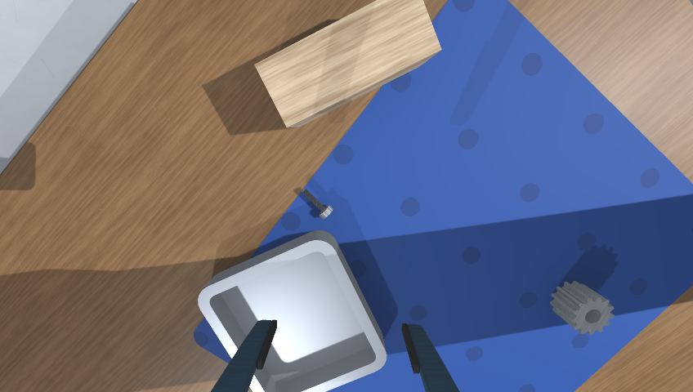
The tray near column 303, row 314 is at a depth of 222 mm.
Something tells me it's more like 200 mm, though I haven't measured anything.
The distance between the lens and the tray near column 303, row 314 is 222 mm.
